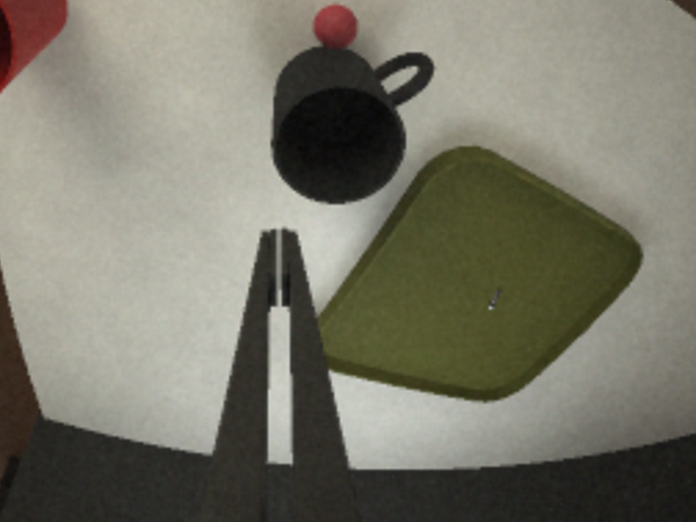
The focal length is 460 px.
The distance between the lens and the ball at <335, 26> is 10.6 inches.
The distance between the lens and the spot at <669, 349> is 26.1 inches.
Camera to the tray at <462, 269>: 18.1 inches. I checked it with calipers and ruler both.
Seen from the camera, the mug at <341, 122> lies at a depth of 13.5 inches.
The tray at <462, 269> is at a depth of 18.1 inches.
